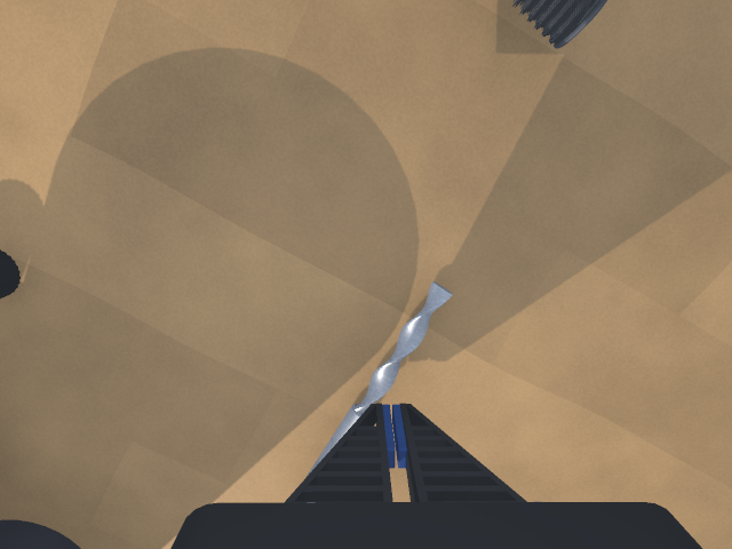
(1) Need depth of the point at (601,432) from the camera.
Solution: About 156 millimetres from the camera.
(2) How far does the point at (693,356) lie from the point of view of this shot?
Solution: Depth: 148 millimetres.
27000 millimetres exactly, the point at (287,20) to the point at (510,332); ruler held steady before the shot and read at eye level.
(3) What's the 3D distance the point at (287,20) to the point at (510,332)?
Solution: About 113 millimetres, going by the photo. Is 27000 millimetres a typo?
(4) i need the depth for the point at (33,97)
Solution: 124 millimetres.
